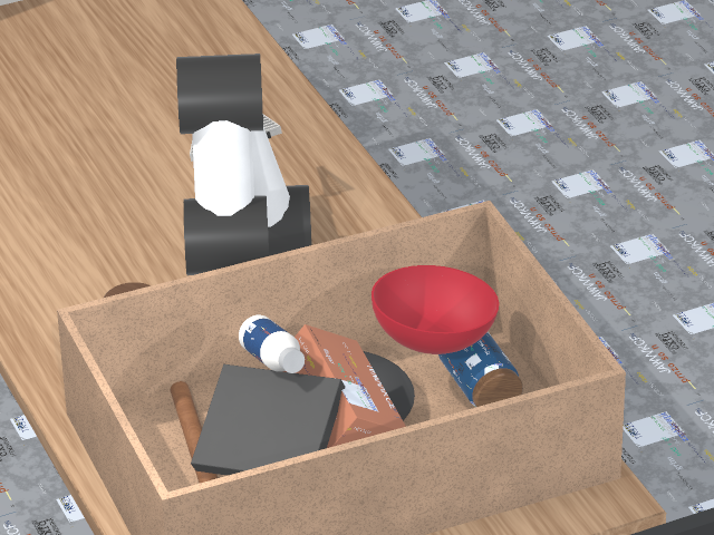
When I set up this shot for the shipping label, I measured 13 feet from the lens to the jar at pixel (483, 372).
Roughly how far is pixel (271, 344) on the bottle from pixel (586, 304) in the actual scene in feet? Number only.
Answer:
4.9
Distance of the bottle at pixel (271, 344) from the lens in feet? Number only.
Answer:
12.6
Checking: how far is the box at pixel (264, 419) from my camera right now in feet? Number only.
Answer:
12.6
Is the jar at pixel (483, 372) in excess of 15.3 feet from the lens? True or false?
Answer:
False
